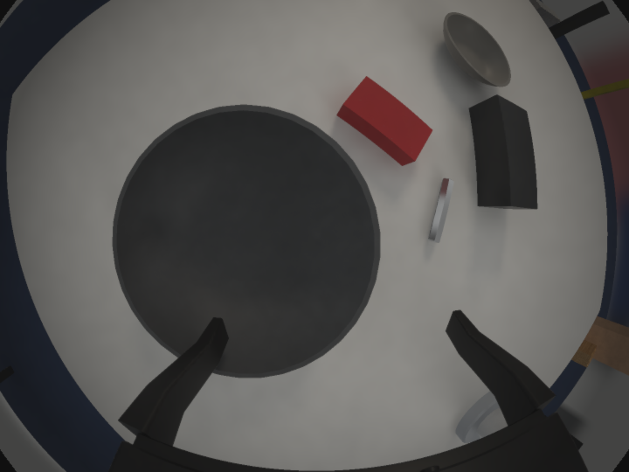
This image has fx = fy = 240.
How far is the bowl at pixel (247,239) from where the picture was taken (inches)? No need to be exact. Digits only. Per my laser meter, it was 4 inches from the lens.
4
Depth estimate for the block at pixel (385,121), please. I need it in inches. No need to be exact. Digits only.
4
